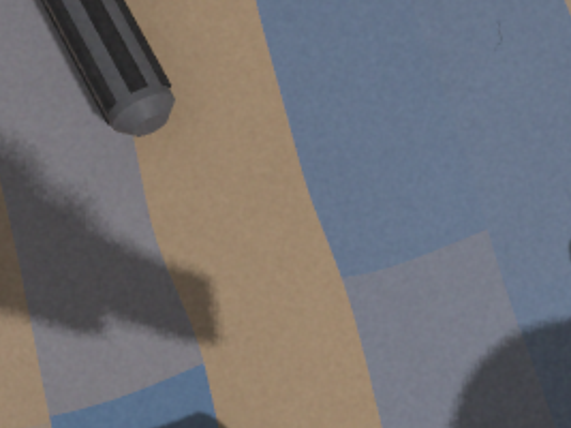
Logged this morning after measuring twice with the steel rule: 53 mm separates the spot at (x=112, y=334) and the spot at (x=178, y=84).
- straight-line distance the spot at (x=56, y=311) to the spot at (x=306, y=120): 64 mm
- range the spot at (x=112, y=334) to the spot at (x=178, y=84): 53 mm
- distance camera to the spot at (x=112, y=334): 210 mm
